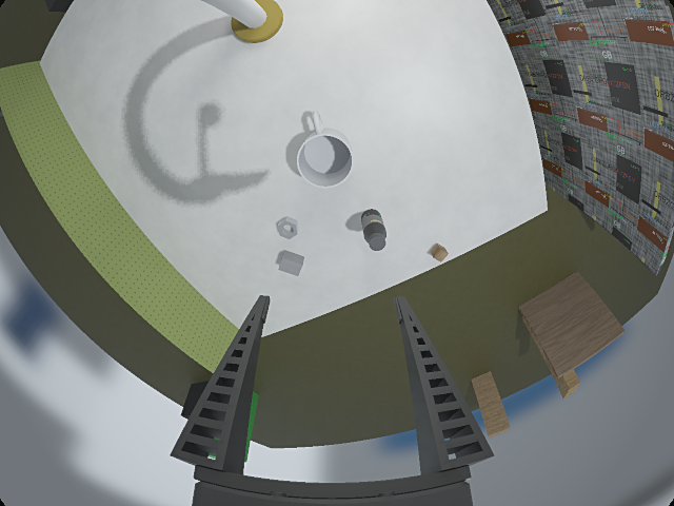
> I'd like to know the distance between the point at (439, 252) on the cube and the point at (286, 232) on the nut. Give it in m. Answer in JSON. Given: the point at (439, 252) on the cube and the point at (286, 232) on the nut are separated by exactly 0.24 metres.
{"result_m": 0.24}
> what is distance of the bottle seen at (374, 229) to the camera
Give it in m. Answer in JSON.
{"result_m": 0.326}
